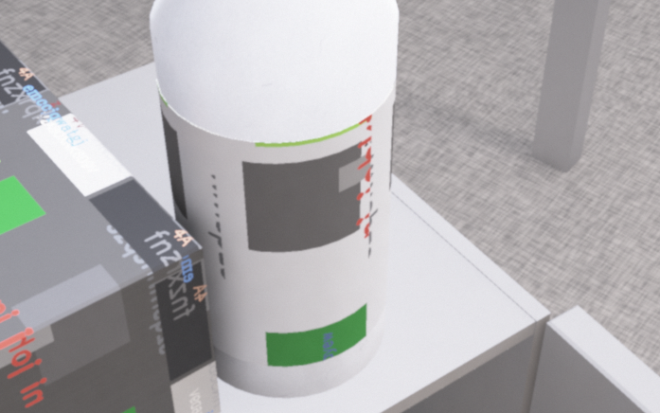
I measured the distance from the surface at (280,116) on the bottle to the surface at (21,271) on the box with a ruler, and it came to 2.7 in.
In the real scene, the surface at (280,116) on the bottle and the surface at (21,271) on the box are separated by 2.7 in, point to point.
